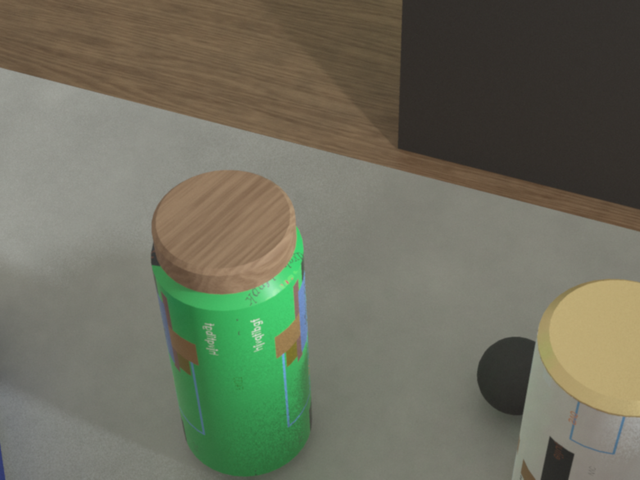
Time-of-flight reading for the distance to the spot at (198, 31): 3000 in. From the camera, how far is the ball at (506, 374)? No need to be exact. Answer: Approximately 22 in.
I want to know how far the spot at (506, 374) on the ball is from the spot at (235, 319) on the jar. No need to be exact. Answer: About 6 in, straight-line.
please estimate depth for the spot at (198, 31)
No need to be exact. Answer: It looks closer to 84 in, so I'd double-check that 3000 in.
